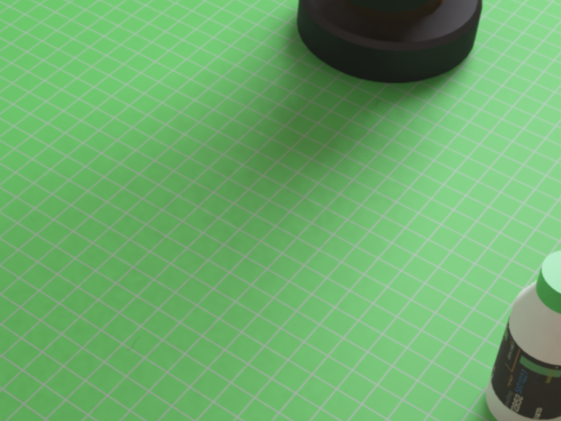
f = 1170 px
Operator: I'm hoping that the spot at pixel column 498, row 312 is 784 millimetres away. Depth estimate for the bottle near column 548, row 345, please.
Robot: Approx. 565 millimetres
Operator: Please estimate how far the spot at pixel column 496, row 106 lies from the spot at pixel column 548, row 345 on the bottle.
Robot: Approx. 269 millimetres
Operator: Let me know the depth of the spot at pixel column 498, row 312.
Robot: Approx. 672 millimetres
